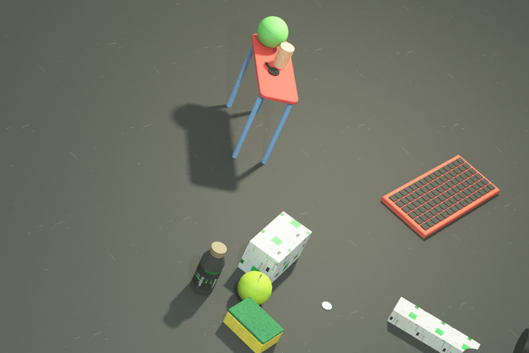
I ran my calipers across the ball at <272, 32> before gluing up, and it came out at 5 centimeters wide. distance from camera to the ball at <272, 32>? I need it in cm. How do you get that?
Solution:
Physical span ≈ 5.0 cm (from the question)
Edge pixels: (257, 32), (287, 32)
Span in the image = 287 - 257 = 30 px
Focal length ≈ 1330 px
Depth = focal length * physical span / span in the image = 1330 * 5.0 / 30 = 221.7 cm
